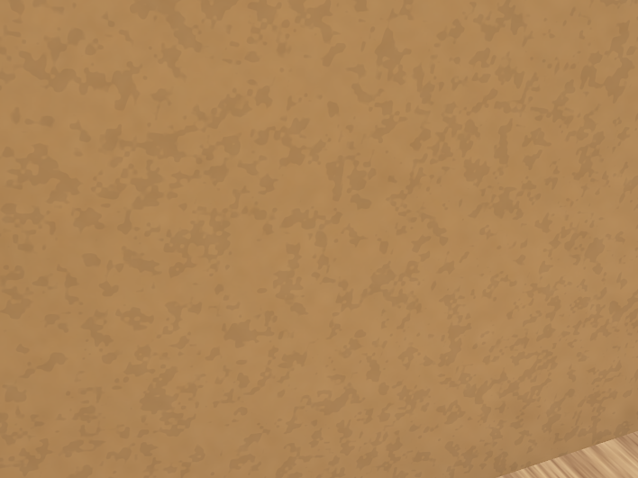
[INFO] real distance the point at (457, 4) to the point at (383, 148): 2.6 cm
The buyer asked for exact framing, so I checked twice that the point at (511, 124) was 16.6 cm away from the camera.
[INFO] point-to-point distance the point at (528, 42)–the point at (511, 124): 1.5 cm
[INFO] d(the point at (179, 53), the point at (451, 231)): 6.2 cm
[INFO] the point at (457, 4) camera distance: 15.1 cm
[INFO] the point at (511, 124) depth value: 16.6 cm
